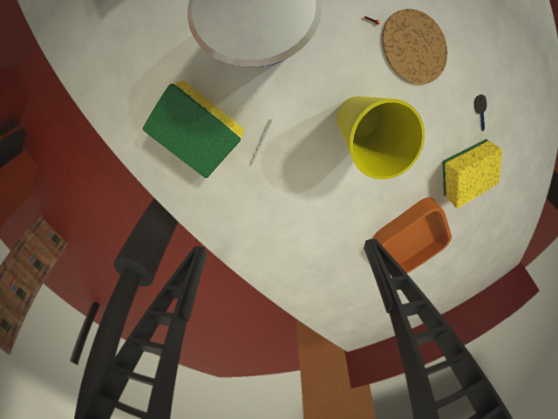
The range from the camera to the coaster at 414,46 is 163 millimeters.
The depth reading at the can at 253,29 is 88 millimeters.
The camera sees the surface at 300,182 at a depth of 272 millimeters.
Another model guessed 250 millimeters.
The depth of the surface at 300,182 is 272 millimeters.
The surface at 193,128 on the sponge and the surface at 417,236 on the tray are 380 millimeters apart.
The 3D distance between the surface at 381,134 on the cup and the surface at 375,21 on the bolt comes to 127 millimeters.
